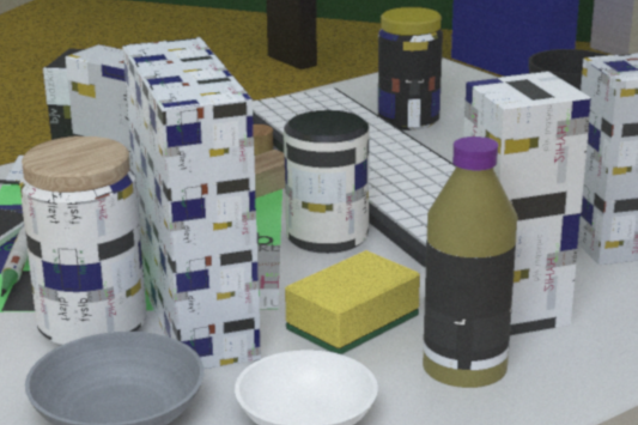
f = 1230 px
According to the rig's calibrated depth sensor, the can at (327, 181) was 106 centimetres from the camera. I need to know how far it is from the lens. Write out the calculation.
Distance ≈ 106.0 cm (from the question)
There's nothing to calculate: the depth is 106.0 cm.
